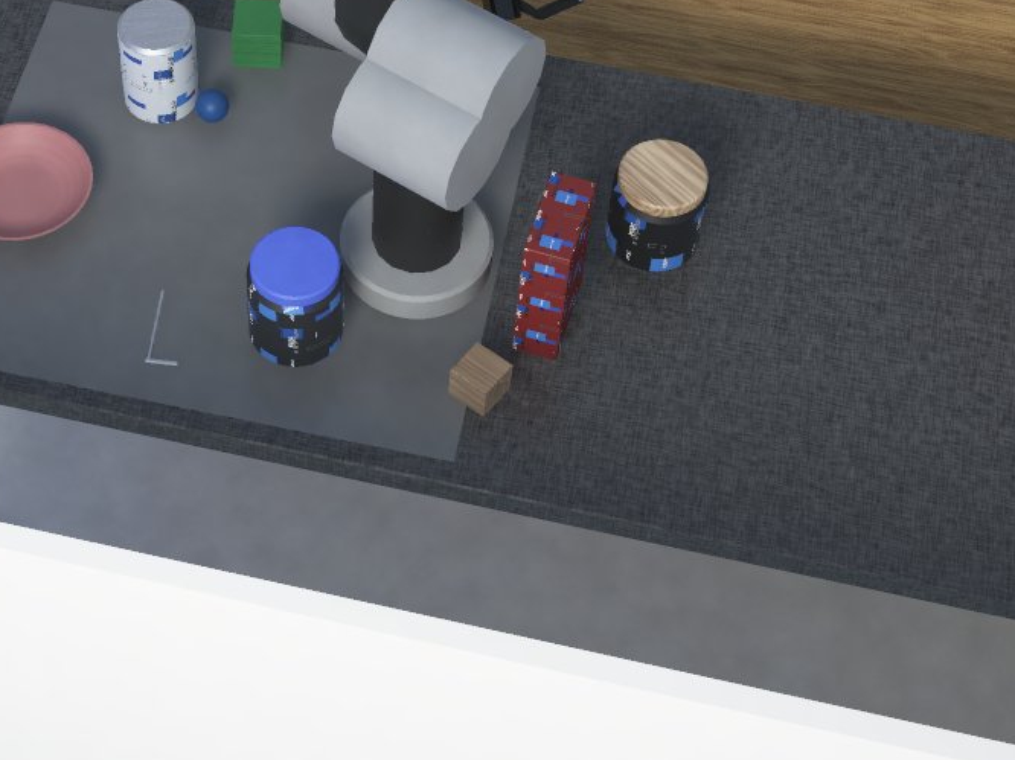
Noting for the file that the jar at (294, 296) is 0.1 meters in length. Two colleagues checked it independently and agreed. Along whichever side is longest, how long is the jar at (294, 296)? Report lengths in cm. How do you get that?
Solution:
Real size = 10.0 cm (your figure)
There's nothing to calculate: the length is 10.0 cm.
